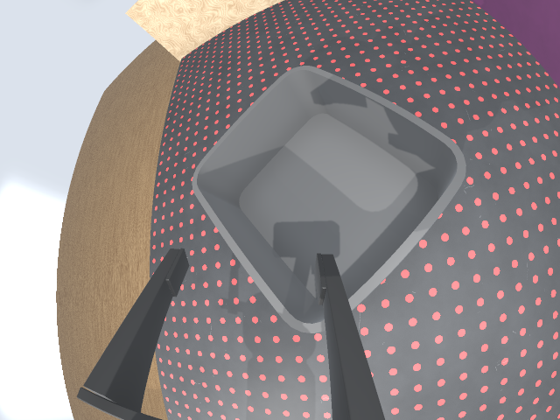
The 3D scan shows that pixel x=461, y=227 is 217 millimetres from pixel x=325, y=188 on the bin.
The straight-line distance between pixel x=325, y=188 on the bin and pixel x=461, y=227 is 217 millimetres.
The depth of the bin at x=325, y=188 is 368 millimetres.
